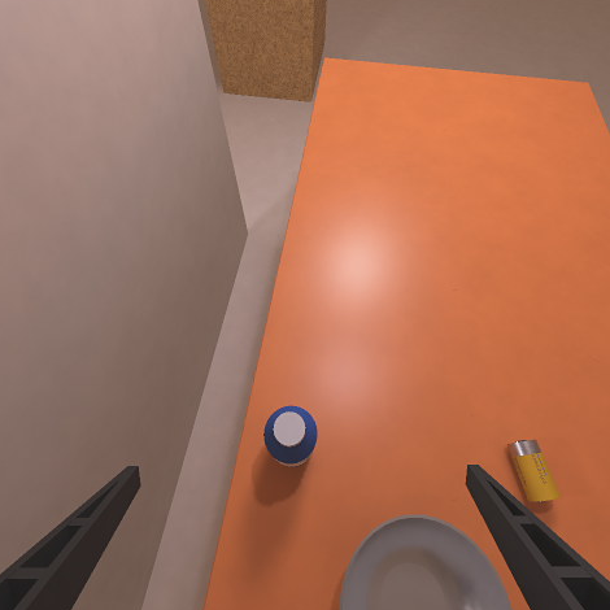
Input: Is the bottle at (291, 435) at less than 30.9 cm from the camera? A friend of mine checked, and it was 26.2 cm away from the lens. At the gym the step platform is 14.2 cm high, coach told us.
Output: yes
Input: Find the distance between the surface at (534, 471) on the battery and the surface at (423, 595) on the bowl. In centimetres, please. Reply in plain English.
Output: Straight line: 14.1 cm.
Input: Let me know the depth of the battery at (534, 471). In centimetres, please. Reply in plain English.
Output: 31.7 cm.
